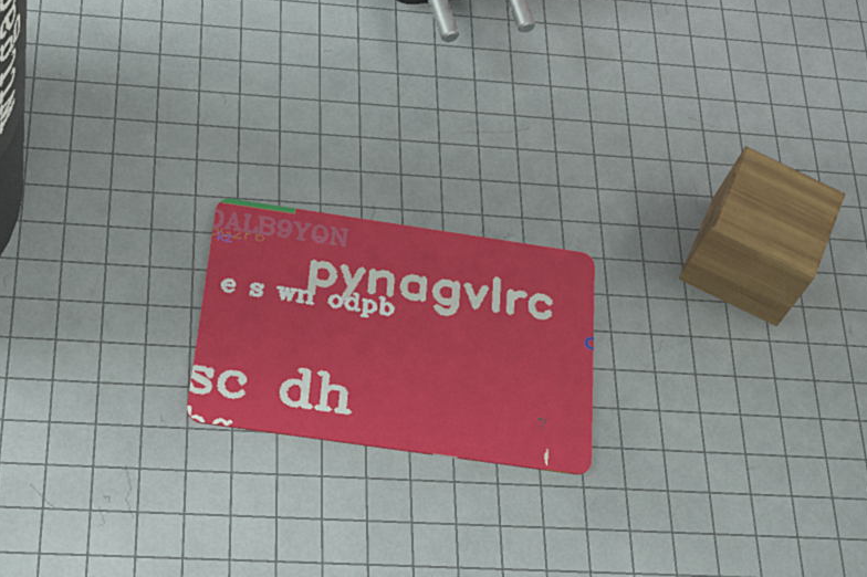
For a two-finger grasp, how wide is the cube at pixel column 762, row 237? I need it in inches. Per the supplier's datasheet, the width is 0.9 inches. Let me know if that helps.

0.9 inches

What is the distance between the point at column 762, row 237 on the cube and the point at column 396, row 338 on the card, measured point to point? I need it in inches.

2.8 inches

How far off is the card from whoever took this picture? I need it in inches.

13.7 inches

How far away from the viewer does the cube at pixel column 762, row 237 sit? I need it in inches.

13.8 inches

